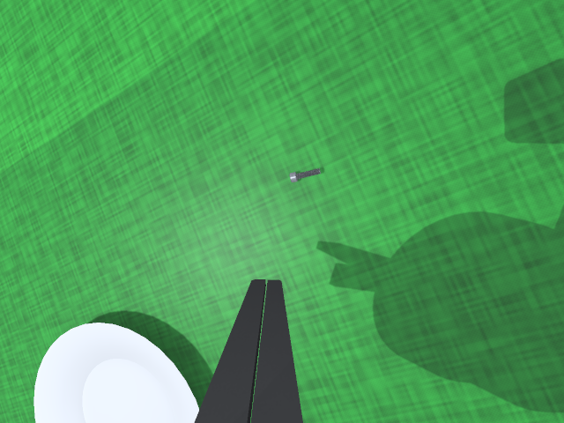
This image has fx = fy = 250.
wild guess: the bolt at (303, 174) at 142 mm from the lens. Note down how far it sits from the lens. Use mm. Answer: 154 mm
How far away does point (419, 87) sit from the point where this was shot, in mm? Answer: 141 mm
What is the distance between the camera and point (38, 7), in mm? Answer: 207 mm
